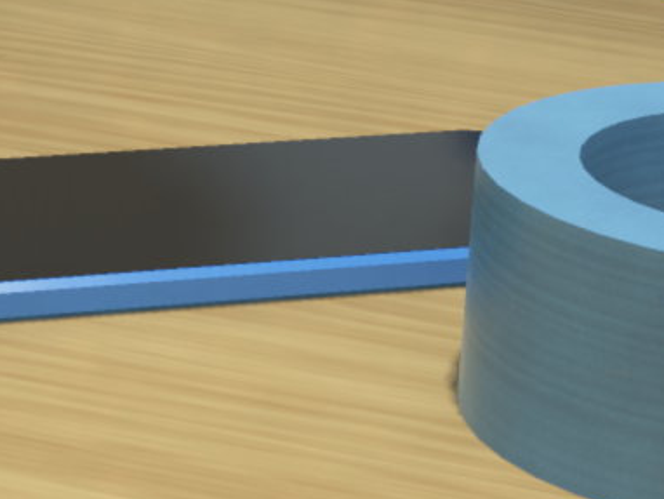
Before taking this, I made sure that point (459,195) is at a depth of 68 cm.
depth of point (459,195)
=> 68 cm
